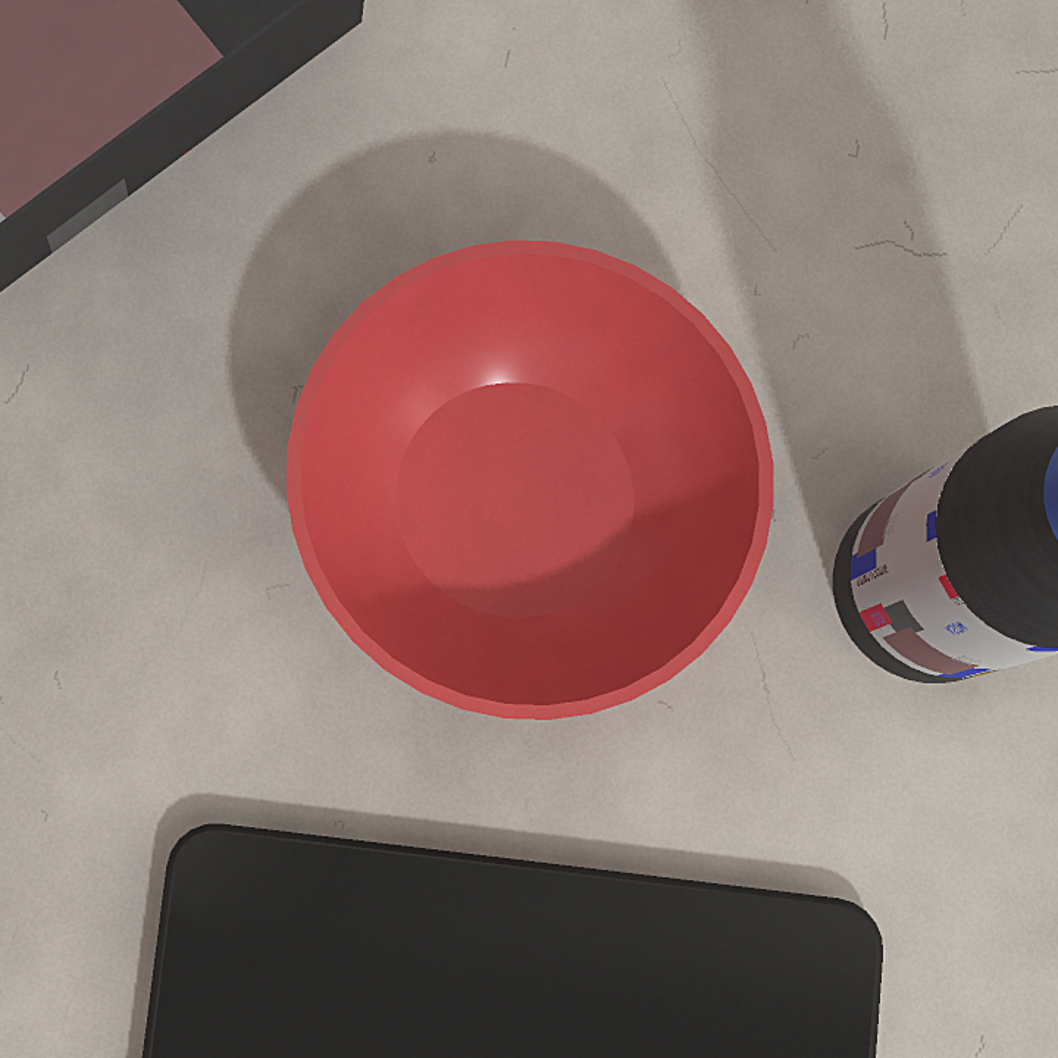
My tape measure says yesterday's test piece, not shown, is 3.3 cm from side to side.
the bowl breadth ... 10 cm
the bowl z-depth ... 47 cm
